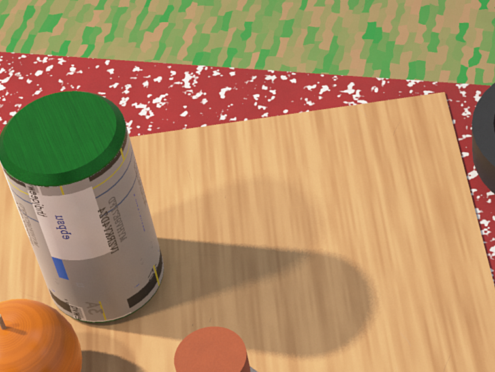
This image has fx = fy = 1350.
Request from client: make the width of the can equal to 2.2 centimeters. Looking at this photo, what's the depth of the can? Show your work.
Actual size ~ 6.4 cm
Edges: (24, 226), (142, 187)
Size in pixels = sqrt((142 - 24)**2 + (226 - 187)**2) = 124 px
Depth = focal length * actual size / size in pixels = 1350 * 6.4 / 124 = 69.7 cm
